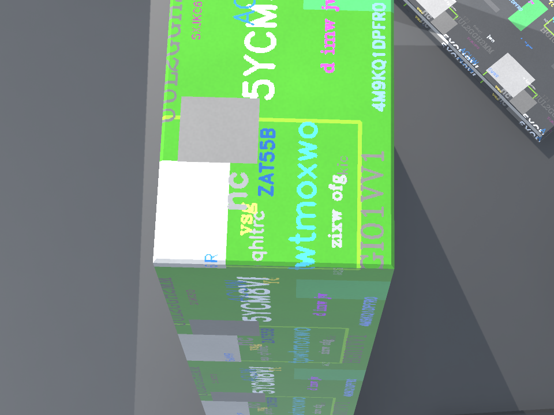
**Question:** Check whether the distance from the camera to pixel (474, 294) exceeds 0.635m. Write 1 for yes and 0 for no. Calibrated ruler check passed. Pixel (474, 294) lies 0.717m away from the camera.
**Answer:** 1

